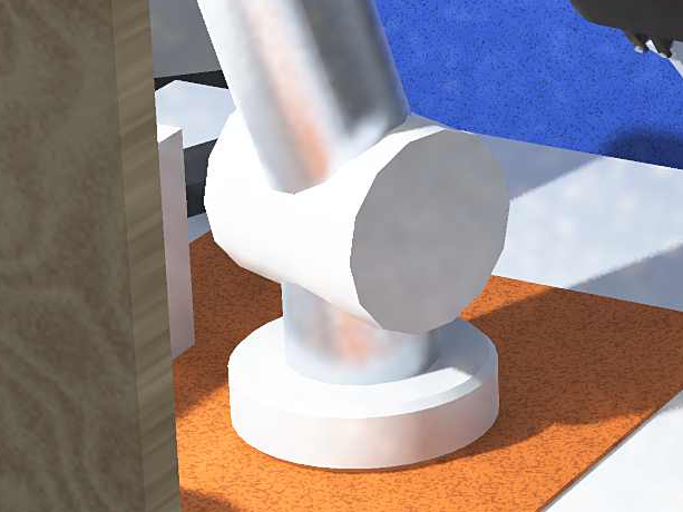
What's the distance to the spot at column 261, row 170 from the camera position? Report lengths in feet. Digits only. 5.9
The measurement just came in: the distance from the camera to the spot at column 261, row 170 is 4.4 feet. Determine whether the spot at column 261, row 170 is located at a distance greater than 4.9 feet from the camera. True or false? False.
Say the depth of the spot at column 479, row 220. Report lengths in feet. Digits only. 4.4
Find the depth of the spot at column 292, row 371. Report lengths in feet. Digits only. 4.5
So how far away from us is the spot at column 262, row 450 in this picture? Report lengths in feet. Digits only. 4.5
